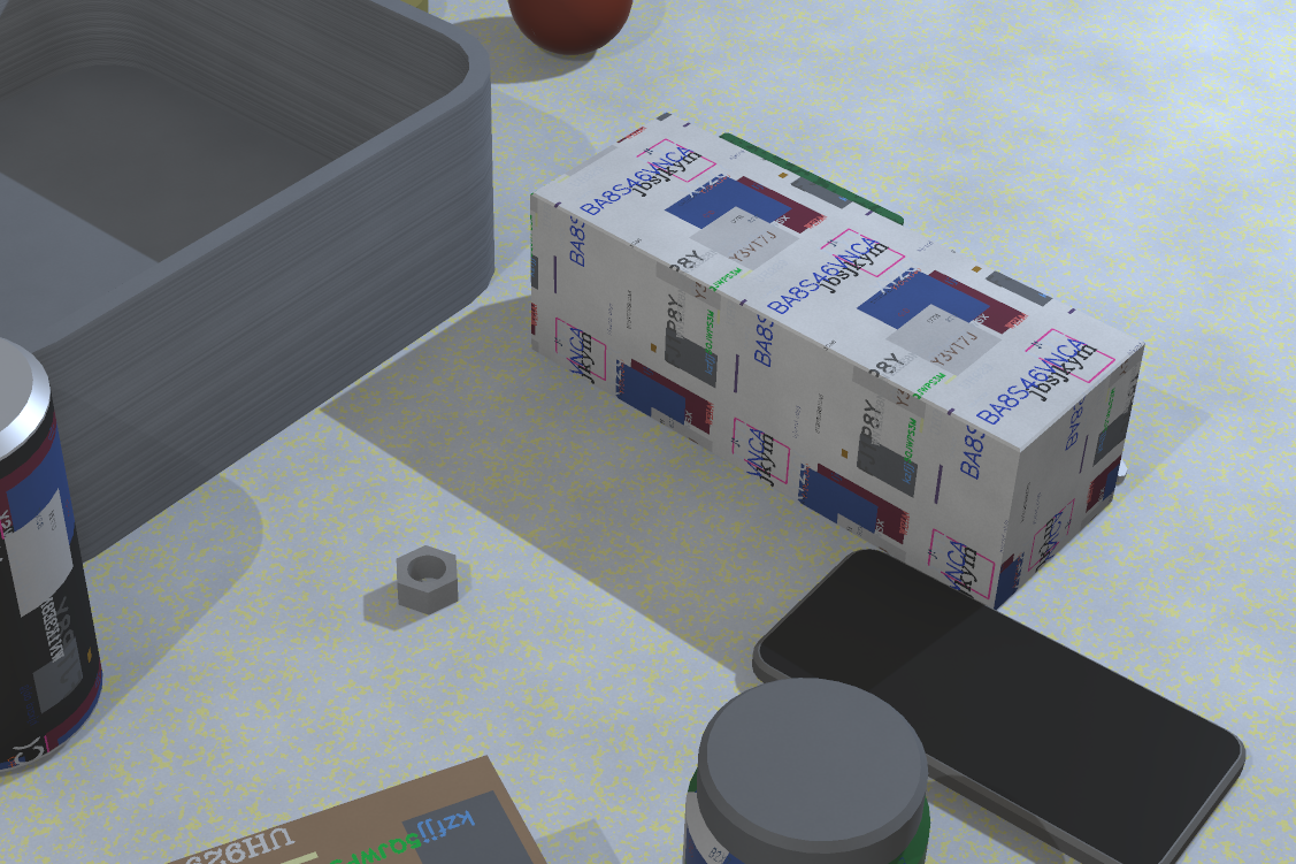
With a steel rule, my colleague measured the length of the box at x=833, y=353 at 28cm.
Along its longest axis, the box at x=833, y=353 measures 28cm.
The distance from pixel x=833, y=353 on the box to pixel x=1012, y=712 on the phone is 15.9cm.
